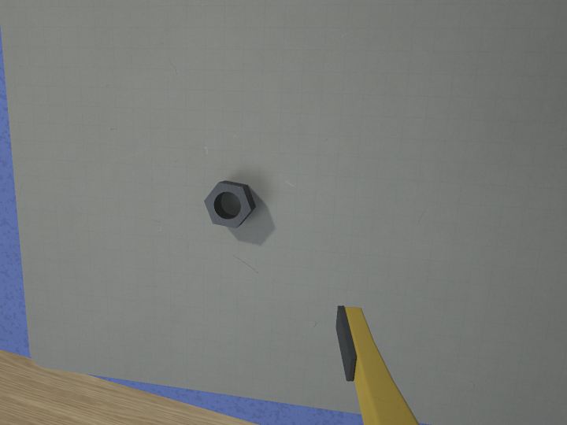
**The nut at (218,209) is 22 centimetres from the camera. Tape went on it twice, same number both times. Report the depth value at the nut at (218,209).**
22 centimetres

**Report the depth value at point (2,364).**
141.1 centimetres

